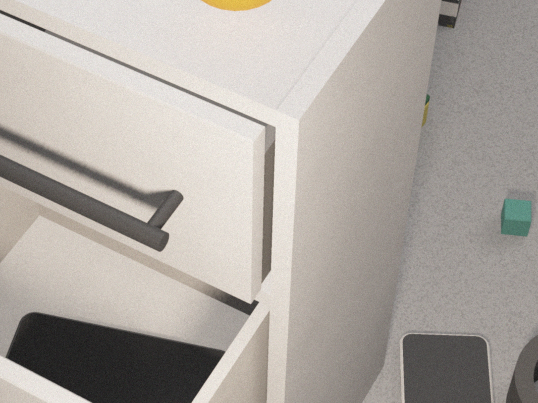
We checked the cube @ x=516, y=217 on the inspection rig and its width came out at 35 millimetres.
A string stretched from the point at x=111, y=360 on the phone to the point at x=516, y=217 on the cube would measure 600 millimetres.
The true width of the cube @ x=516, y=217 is 35 millimetres.
